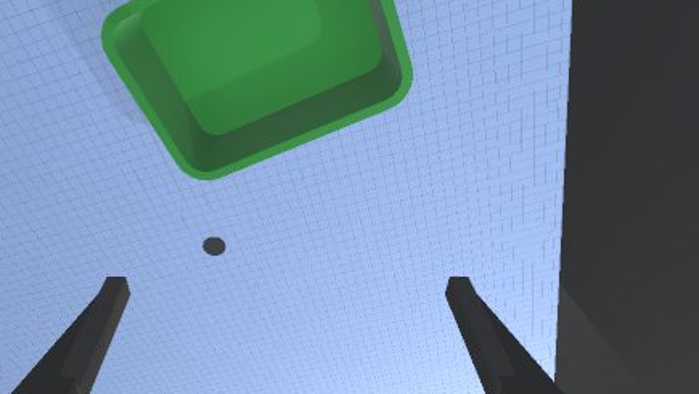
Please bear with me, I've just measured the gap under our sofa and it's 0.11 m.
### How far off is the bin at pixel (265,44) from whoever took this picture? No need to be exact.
Roughly 0.29 m.

